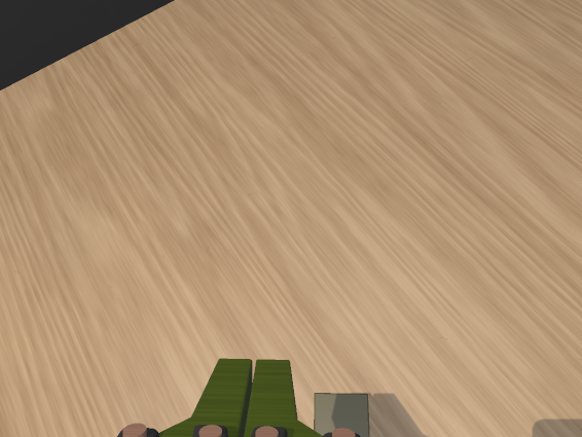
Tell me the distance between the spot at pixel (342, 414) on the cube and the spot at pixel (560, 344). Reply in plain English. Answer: I get 4.9 inches.
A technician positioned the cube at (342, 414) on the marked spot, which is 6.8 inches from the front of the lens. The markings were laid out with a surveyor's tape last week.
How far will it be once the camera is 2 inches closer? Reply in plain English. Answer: It works out to 4.8 inches.
